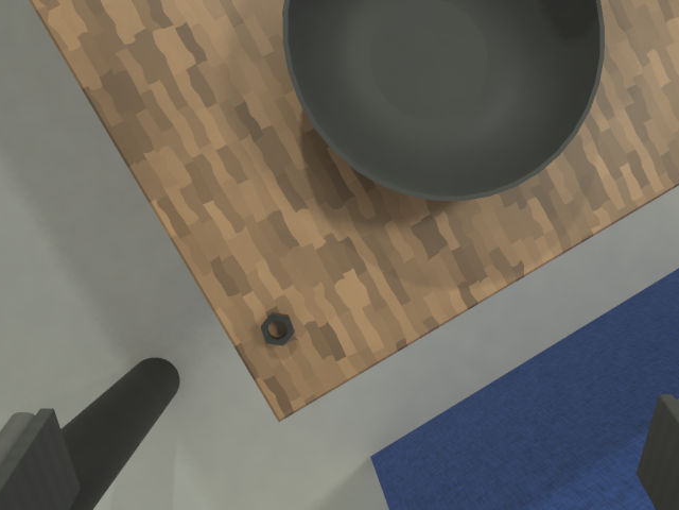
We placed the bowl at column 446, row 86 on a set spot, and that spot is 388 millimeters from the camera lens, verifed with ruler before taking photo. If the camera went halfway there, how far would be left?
194 millimeters.
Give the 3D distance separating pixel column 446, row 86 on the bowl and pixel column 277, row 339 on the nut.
203 millimeters.
